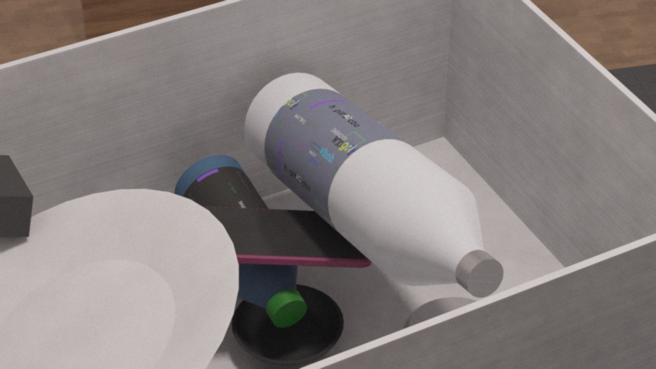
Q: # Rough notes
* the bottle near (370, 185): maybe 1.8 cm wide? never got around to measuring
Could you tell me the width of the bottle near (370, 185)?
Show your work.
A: Distance ~ 121.8 cm
Edges: (343, 236), (411, 146)
Apparent size = sqrt((411 - 343)**2 + (236 - 146)**2) = 113 px
Focal length ~ 1600 px
Physical size = distance * apparent size / focal length = 121.8 * 113 / 1600 = 8.6 cm
